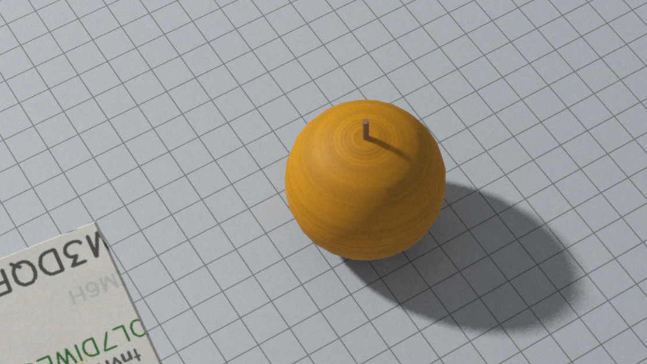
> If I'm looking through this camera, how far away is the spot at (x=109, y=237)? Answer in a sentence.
In camera coordinates, the spot at (x=109, y=237) has a depth of 24.6 inches.
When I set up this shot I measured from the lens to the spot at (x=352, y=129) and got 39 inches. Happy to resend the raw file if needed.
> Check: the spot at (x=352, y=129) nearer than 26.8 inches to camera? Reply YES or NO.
NO.
